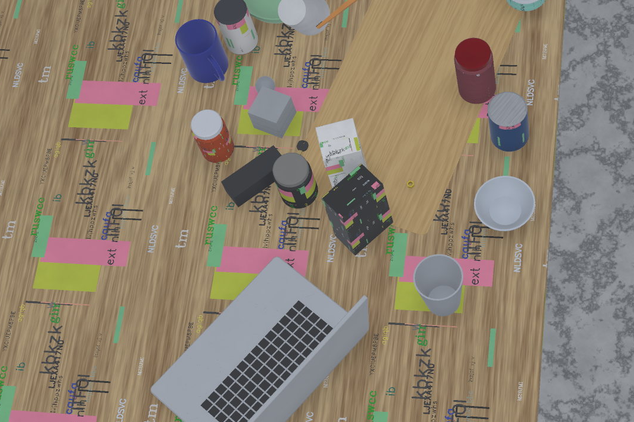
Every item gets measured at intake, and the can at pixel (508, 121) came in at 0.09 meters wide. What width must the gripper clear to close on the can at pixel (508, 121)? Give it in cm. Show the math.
Physical span = 9.0 cm (from the question)
No estimate is needed, so the answer is 9.0 cm.
